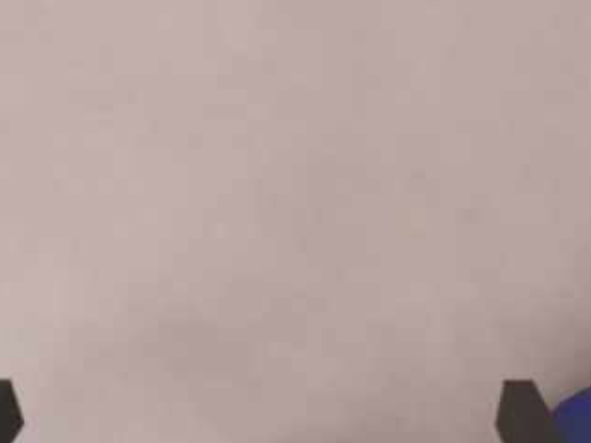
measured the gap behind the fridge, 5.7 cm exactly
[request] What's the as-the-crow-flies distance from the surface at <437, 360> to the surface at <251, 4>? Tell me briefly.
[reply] Straight line: 12.3 cm.
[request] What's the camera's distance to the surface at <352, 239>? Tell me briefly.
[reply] About 16.2 cm from the camera.
